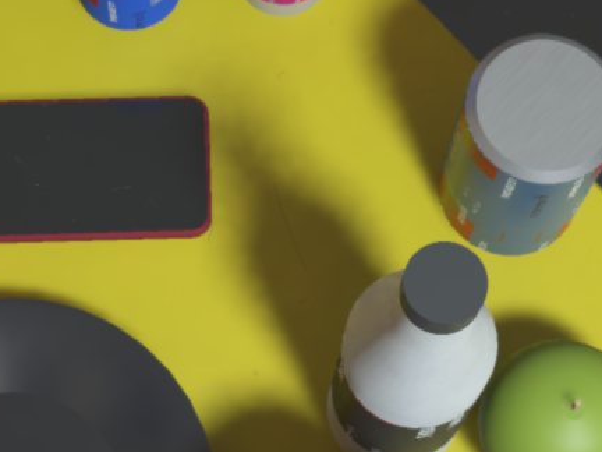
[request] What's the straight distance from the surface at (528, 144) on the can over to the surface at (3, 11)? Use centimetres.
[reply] Approx. 28.4 centimetres.
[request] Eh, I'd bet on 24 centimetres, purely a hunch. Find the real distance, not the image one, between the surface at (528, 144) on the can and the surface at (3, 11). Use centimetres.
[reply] Approx. 28.4 centimetres.
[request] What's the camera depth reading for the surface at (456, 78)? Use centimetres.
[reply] Approx. 100 centimetres.
